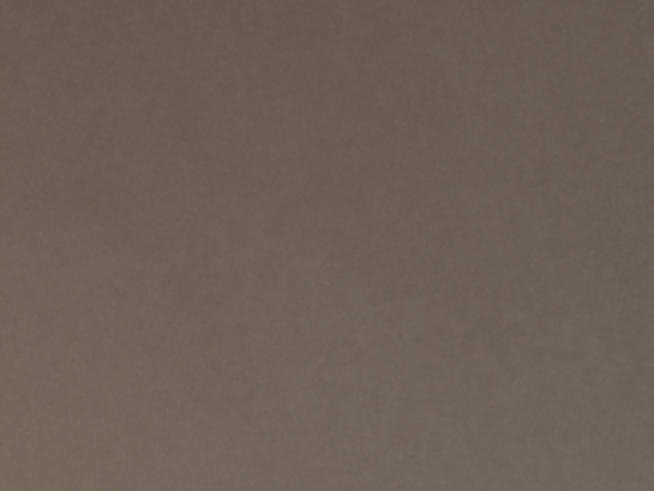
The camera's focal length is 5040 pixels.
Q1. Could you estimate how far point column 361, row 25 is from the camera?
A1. around 56.8 cm

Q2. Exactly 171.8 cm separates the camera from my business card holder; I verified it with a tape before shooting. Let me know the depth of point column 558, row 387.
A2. around 57.8 cm

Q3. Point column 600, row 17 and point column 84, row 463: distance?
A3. around 13.7 cm

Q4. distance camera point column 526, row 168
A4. around 56.2 cm

